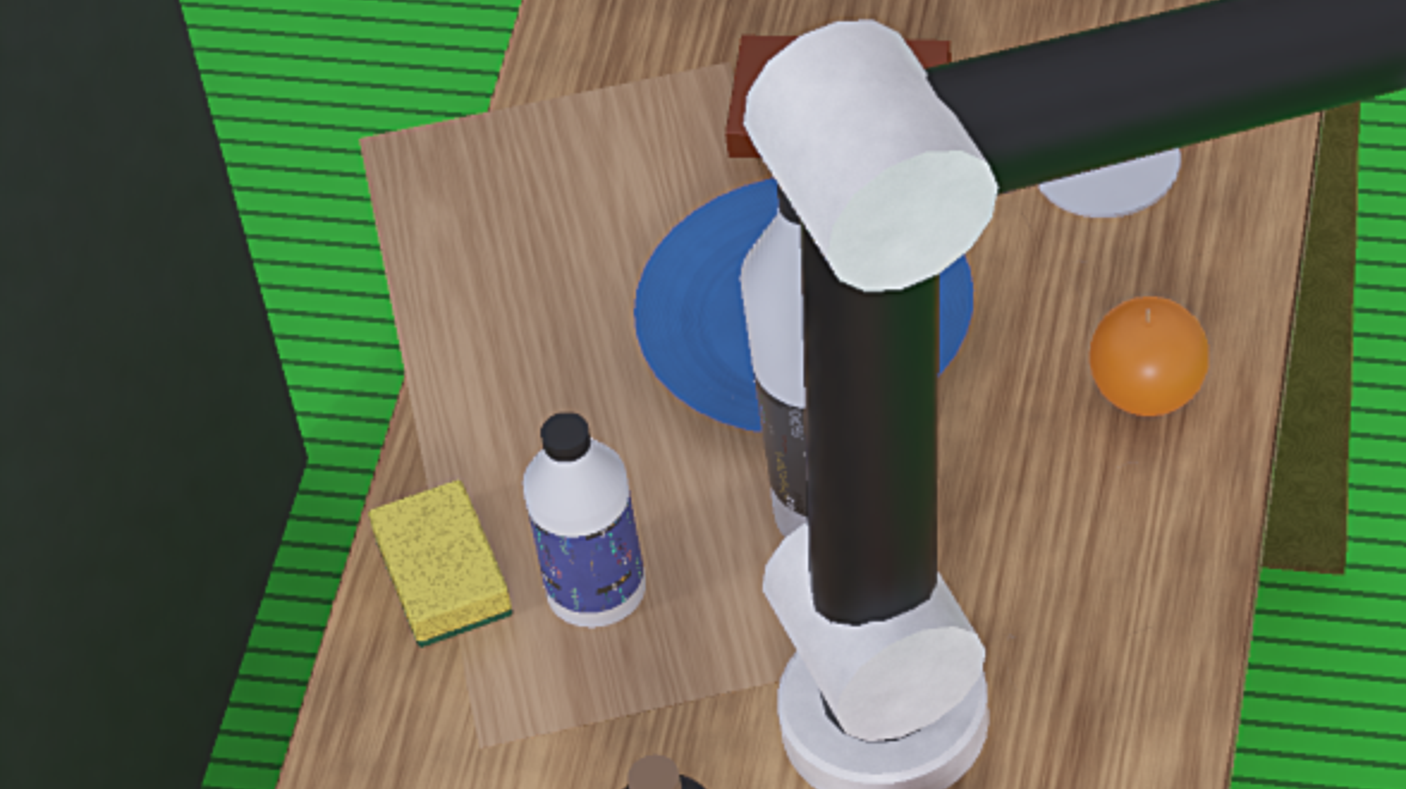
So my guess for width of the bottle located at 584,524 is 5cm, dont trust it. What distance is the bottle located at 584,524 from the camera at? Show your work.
True size ≈ 6.4 cm
Endpoints: (531, 529), (632, 509)
Size in the image = √((632 − 531)² + (529 − 509)²) = 103 px
Focal length ≈ 4170 px
Depth = focal length × true size / size in the image = 4170 × 6.4 / 103 = 259.1 cm
